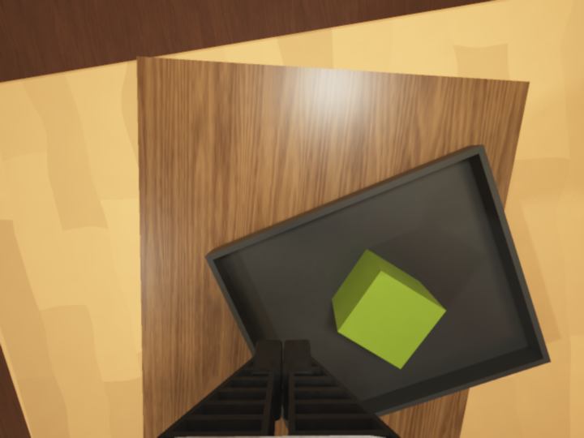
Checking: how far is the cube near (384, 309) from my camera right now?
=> around 0.19 m
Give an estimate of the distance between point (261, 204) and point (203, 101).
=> around 0.079 m
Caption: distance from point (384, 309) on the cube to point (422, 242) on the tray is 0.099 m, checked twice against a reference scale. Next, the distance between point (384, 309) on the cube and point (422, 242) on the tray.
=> 0.099 m
